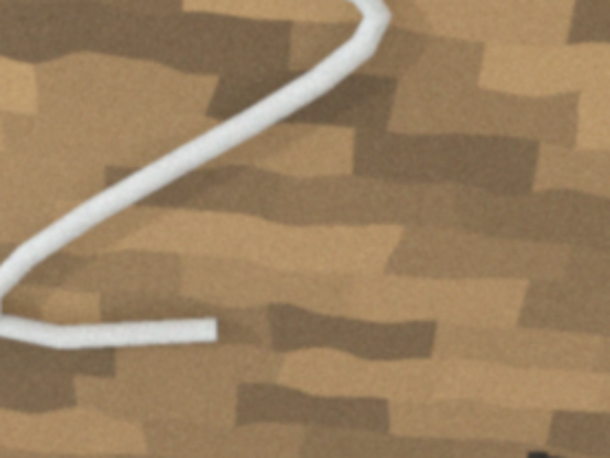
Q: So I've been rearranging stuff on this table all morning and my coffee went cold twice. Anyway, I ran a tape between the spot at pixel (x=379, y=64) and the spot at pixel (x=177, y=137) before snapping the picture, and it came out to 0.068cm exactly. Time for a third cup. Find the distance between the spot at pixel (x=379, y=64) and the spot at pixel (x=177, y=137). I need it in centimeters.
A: It looks closer to 3.9cm, so I'd double-check that 0.068cm.
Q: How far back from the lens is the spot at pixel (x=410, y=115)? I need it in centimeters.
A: The spot at pixel (x=410, y=115) sits about 20.2cm away.
